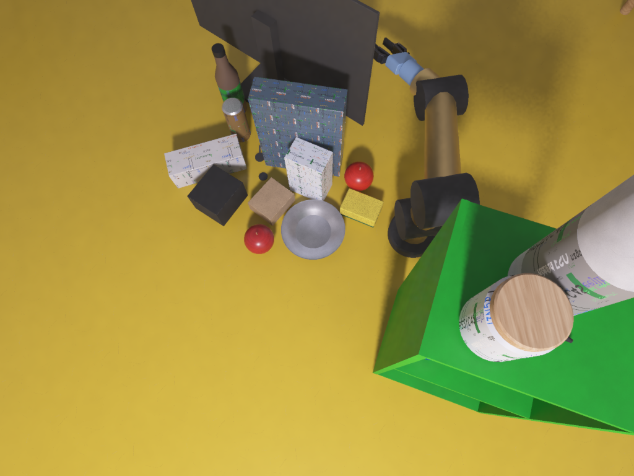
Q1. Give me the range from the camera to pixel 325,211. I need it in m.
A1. Approximately 1.121m

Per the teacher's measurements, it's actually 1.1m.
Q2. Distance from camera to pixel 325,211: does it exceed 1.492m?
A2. No

